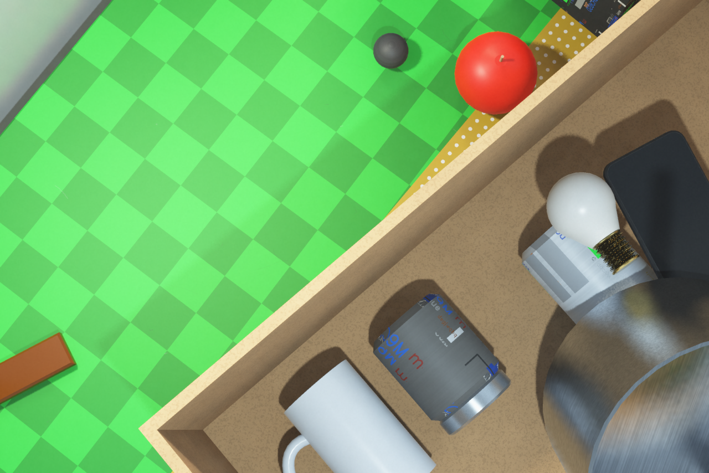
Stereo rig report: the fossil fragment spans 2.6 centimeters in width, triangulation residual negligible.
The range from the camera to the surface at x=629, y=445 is 87.4 centimeters.
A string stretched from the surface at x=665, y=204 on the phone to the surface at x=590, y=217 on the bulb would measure 7.8 centimeters.
